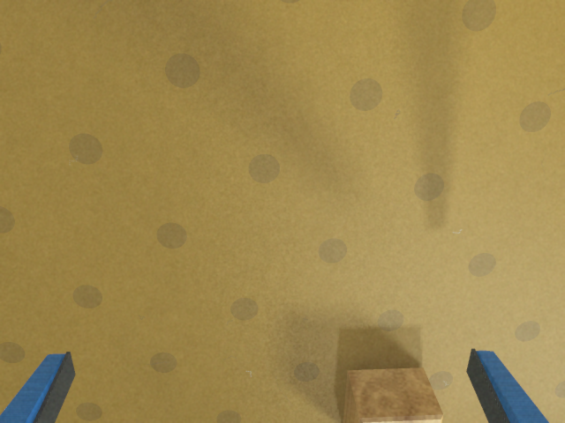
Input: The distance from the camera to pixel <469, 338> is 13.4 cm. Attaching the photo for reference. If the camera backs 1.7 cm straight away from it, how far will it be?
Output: It works out to 15.1 cm.
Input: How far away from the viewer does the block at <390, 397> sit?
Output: Depth: 12.7 cm.
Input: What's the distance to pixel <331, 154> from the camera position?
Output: That's 11 cm.
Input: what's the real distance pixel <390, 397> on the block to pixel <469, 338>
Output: It comes to 2.5 cm.
